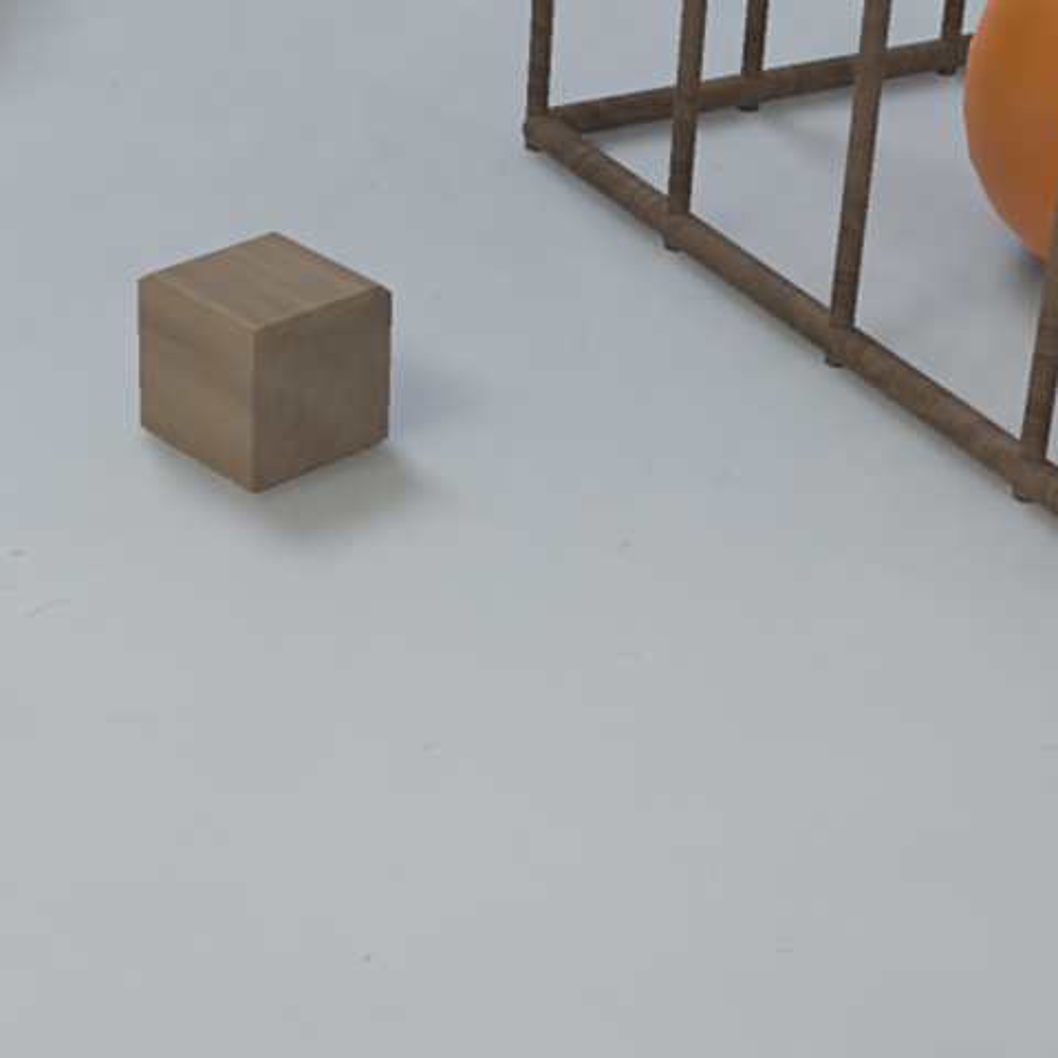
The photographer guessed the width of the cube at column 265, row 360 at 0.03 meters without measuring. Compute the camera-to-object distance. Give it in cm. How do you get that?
True size ≈ 3.7 cm
Edges: (138, 365), (387, 360)
Apparent size = √((387 - 138)² + (365 - 360)²) = 249 px
Focal length ≈ 2900 px
Depth = focal length × true size / apparent size = 2900 × 3.7 / 249 = 43.1 cm
